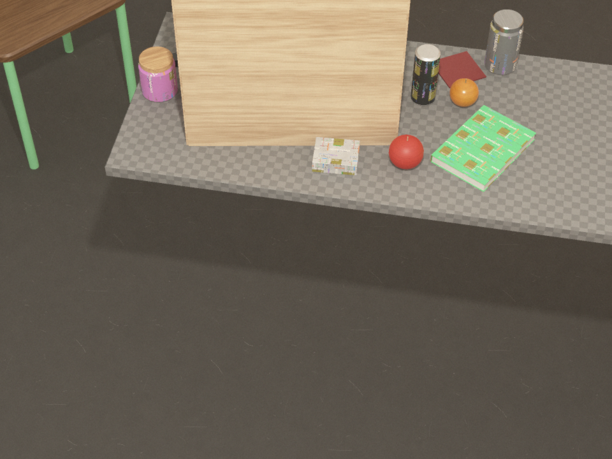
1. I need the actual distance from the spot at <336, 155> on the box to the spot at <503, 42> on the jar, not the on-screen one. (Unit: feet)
1.5ft
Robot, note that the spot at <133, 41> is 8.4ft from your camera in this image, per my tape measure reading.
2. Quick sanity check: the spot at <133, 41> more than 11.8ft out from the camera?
No
